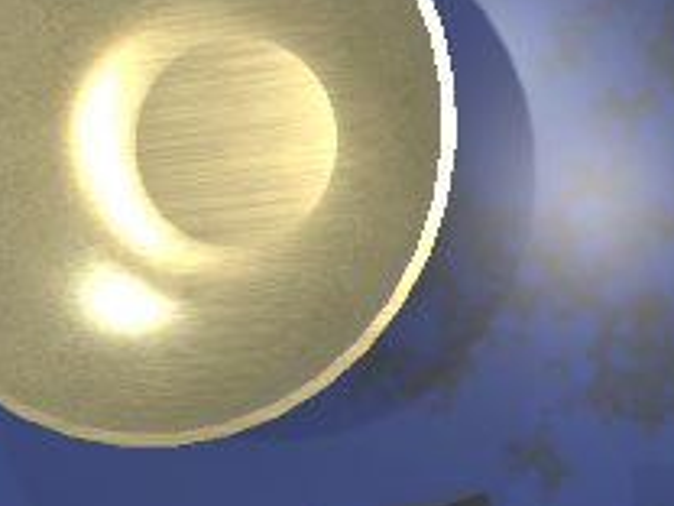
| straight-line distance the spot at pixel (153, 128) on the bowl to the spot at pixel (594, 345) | 14.2 centimeters |
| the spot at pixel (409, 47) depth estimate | 22.3 centimeters |
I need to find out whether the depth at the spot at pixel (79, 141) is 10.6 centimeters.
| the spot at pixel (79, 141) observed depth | 27.7 centimeters |
